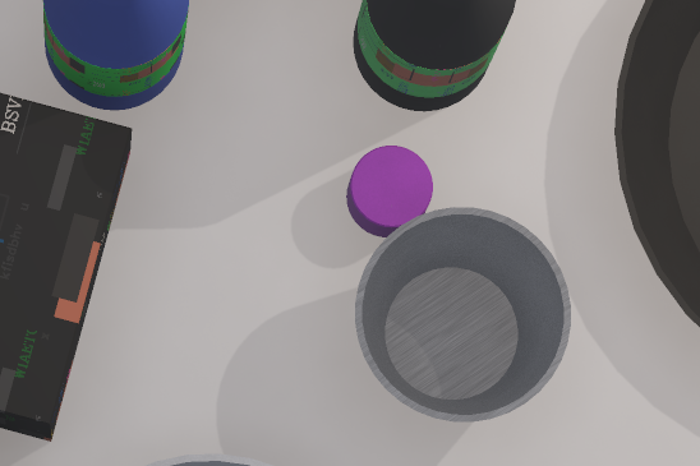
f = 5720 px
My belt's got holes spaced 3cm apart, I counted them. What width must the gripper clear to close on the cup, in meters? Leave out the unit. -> 0.09
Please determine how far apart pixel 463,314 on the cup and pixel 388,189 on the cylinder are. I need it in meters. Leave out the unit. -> 0.07
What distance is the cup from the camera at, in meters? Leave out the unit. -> 2.44
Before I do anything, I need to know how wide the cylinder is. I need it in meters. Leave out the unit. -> 0.04
